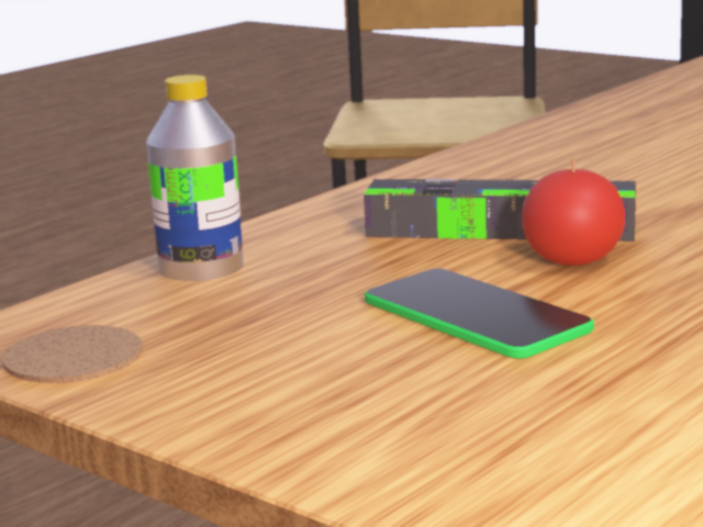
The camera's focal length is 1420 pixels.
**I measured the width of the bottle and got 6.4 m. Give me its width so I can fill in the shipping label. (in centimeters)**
That 6.4 m doesn't fit this picture. I'd estimate 6.4 centimetres.

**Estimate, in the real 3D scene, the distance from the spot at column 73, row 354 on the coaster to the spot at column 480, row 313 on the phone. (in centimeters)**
about 27.4 centimetres

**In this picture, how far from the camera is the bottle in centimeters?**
about 105.5 centimetres

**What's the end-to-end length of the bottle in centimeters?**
about 15.3 centimetres

